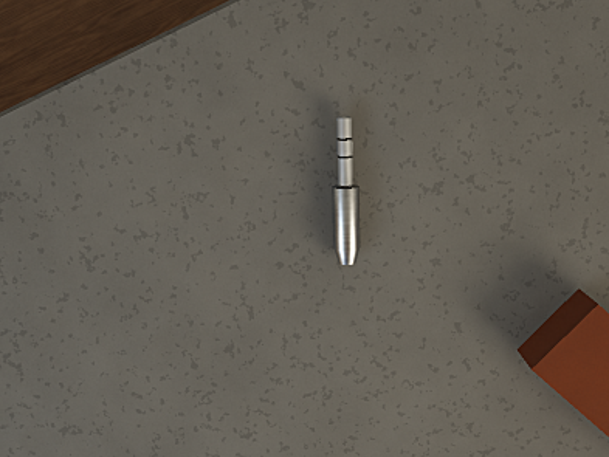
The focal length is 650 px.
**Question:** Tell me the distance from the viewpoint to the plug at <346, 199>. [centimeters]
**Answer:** Approximately 27.6 centimeters

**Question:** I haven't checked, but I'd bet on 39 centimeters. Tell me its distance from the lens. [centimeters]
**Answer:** Approximately 27.6 centimeters

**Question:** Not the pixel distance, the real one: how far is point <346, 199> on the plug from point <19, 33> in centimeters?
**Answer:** Approximately 83.2 centimeters

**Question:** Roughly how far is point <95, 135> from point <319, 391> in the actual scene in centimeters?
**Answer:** Approximately 15.4 centimeters

